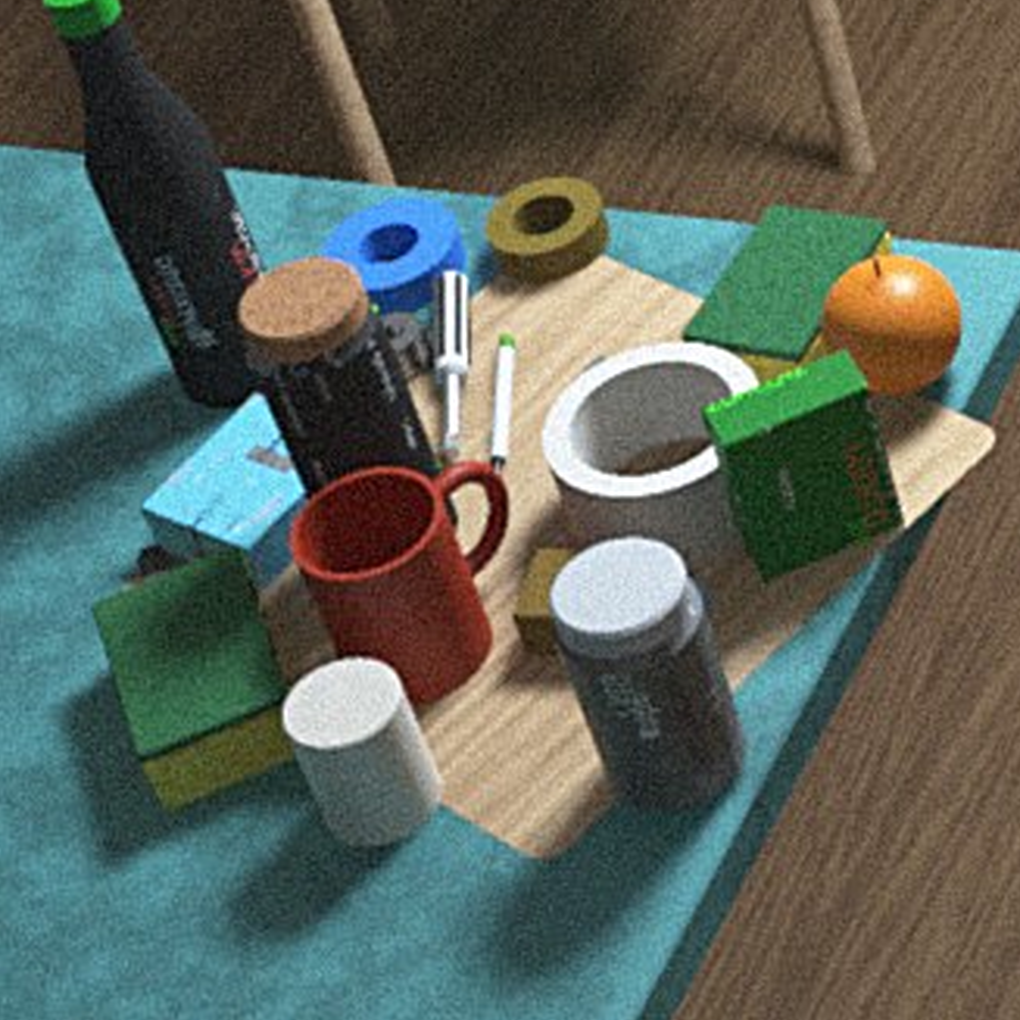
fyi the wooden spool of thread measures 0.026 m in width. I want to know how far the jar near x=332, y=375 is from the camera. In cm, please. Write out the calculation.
True span: about 5.8 cm
Endpoints: (269, 407), (394, 358)
Span in the image = sqrt((394 - 269)^2 + (407 - 358)^2) = 134 px
Focal length: about 3360 px
Distance = focal length * true span / span in the image = 3360 * 5.8 / 134 = 145.4 cm
